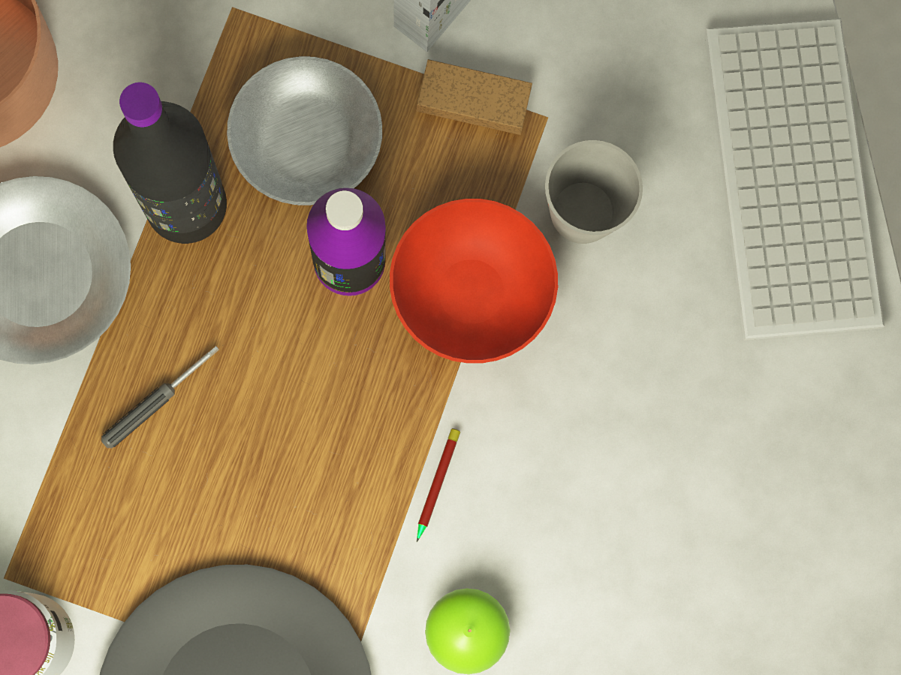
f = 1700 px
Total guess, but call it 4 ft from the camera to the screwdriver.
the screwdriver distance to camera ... 5 ft
